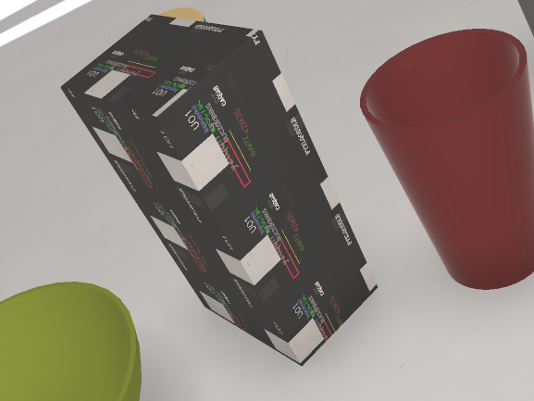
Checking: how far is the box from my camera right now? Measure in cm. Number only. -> 35.8
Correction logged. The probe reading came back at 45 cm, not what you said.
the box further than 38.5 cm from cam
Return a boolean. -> True
